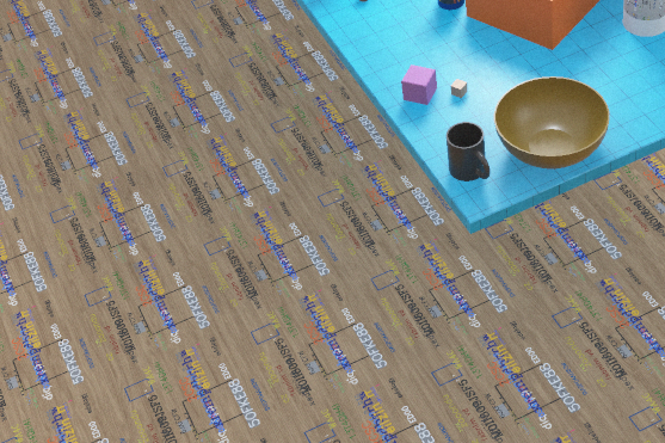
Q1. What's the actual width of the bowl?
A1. Approx. 0.2m

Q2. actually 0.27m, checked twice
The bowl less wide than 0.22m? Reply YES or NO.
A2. NO

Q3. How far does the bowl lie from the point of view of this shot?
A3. Approx. 3.22m

